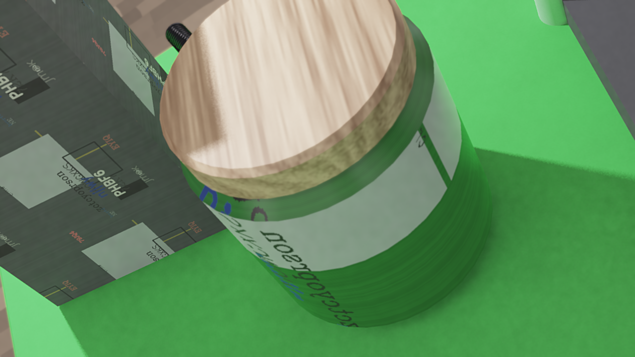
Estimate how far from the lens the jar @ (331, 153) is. About 23.1 cm.
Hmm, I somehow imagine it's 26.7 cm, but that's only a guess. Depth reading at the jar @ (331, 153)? About 23.1 cm.
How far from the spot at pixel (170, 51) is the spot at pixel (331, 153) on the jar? About 23.9 cm.
